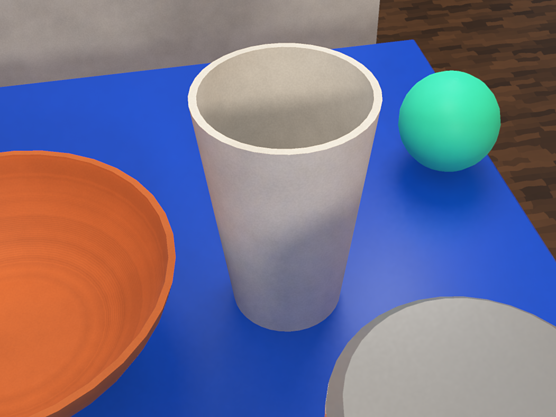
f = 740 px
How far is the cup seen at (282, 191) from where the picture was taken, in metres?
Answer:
0.261 metres
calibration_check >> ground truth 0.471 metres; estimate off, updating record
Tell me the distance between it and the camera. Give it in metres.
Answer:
0.471 metres
